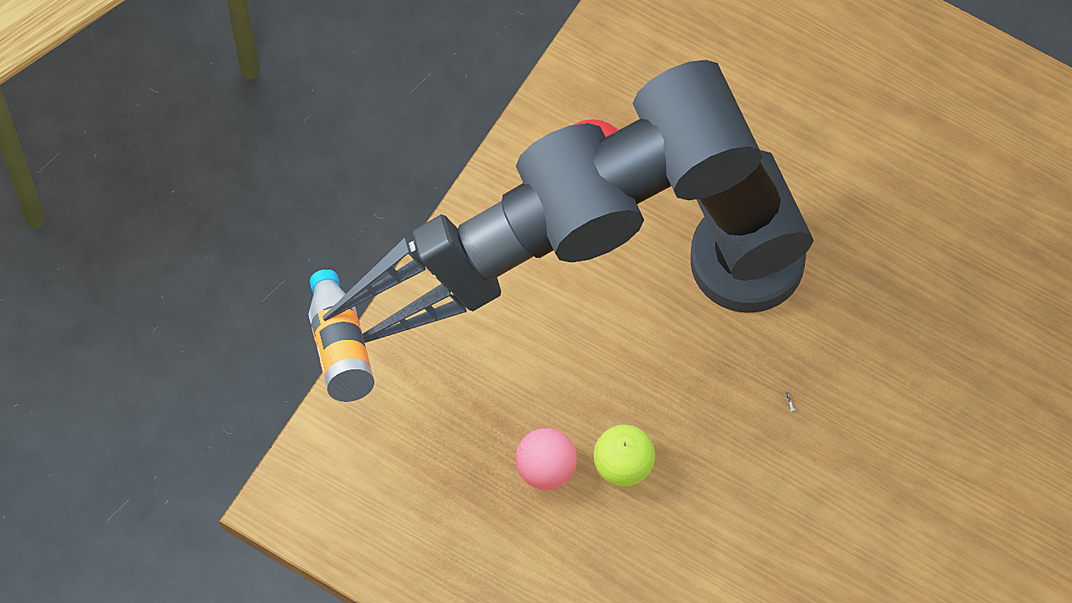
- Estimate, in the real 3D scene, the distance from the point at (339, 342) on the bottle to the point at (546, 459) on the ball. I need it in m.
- 0.29 metres
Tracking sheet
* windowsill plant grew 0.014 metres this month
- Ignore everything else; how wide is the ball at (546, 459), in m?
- 0.07 metres
